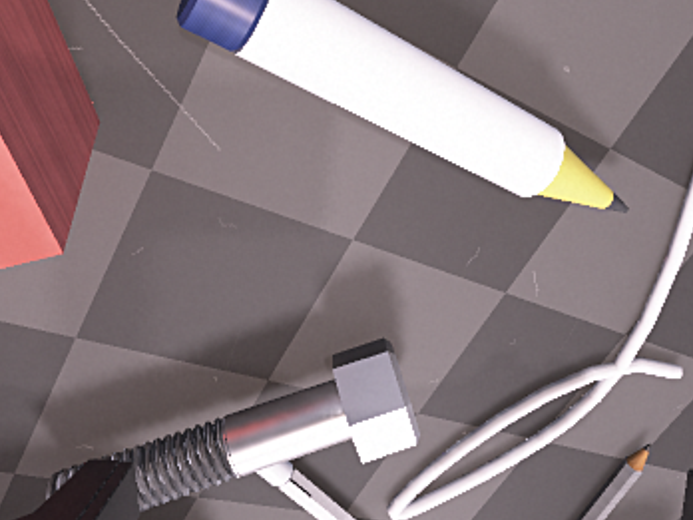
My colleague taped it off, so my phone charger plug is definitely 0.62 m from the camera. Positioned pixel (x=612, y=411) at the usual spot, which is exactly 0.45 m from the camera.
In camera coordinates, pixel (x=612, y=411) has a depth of 0.45 m.
